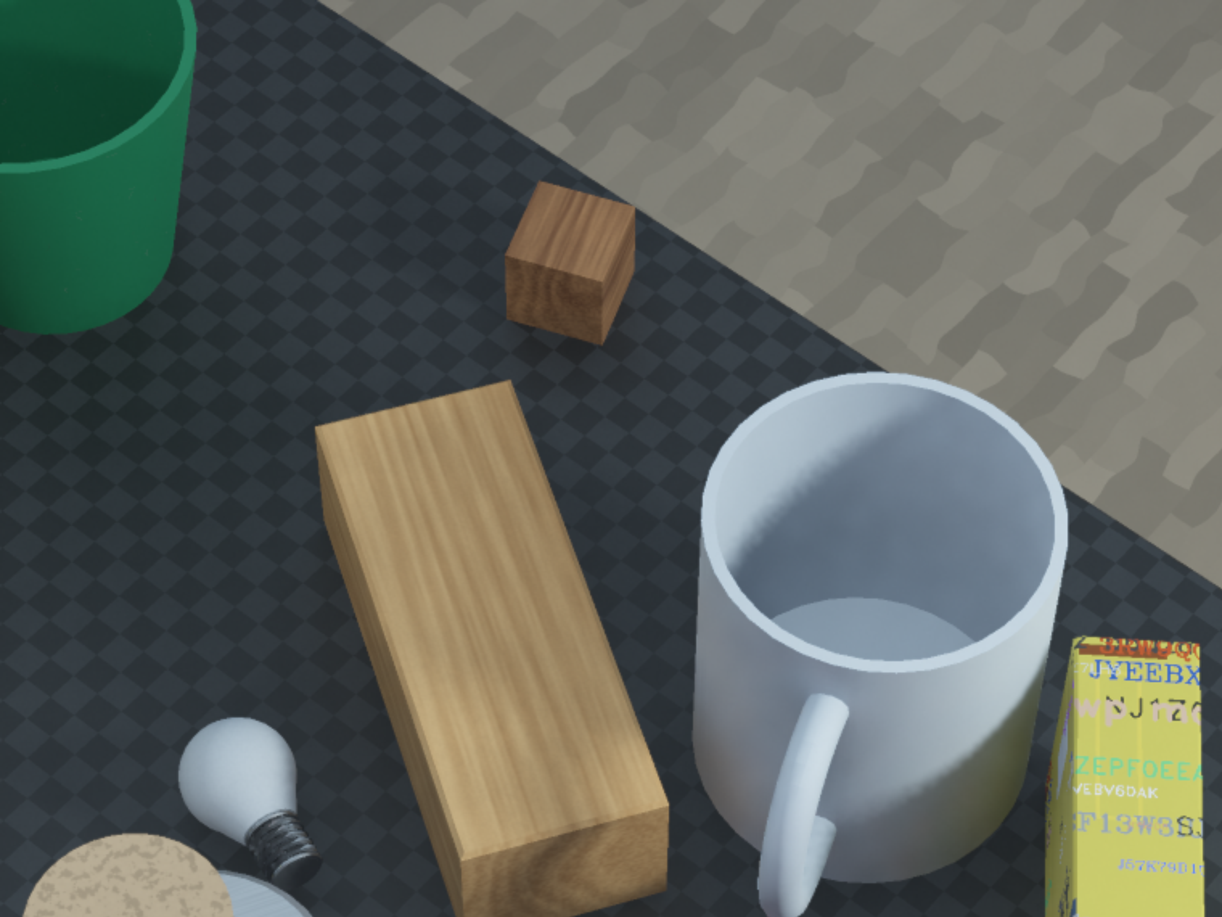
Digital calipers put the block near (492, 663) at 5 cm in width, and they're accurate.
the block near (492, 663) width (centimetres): 5
